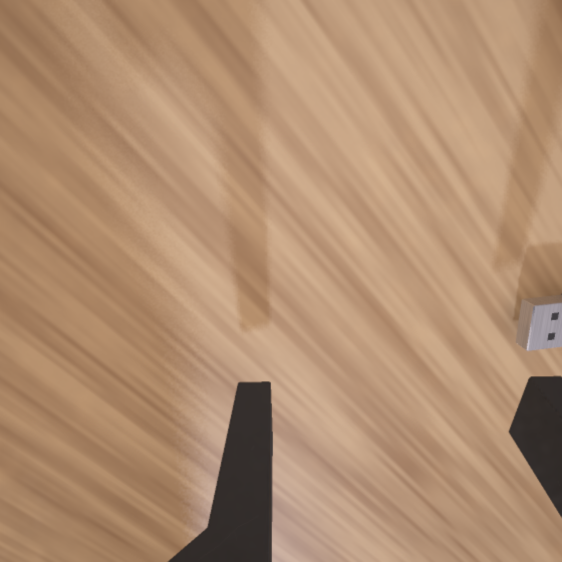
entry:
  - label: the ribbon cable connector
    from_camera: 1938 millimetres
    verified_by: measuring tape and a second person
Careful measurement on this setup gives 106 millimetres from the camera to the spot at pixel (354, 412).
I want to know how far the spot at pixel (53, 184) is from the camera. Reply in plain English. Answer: The depth of the spot at pixel (53, 184) is 79 millimetres.
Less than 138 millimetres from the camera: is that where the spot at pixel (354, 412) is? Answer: yes
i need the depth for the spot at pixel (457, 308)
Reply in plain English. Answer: The depth at the spot at pixel (457, 308) is 99 millimetres.
